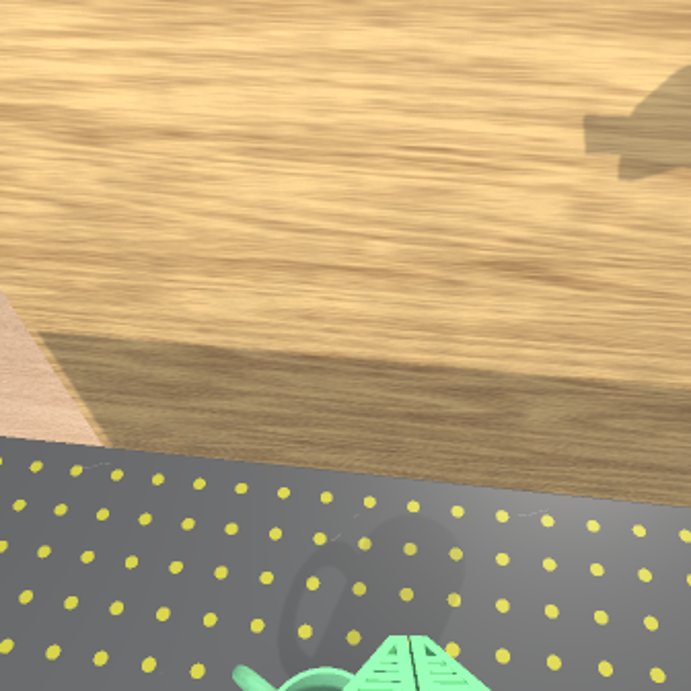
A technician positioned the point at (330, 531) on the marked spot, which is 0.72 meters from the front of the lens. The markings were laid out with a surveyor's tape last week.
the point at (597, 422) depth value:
1.128 meters
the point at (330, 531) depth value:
0.72 meters
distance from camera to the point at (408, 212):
0.825 meters
